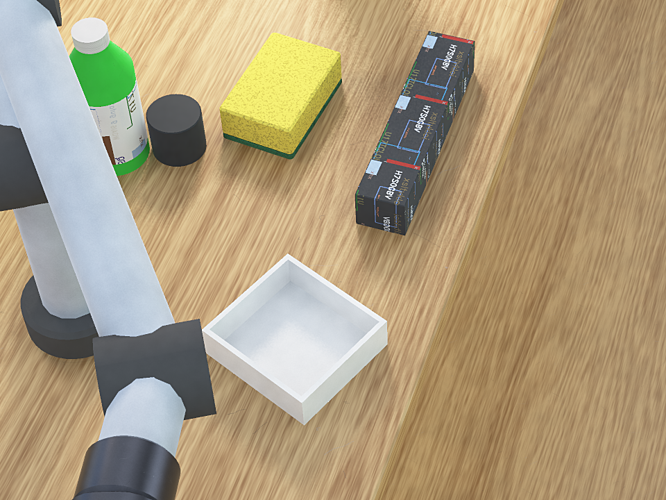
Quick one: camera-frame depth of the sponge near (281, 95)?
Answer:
4.6 feet.
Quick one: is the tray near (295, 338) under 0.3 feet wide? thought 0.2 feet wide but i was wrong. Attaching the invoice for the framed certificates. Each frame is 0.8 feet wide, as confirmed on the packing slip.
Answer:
No.
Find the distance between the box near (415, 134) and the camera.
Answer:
4.5 feet.
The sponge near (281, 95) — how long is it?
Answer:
0.4 feet.
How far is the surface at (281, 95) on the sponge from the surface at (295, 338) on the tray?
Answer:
0.8 feet.
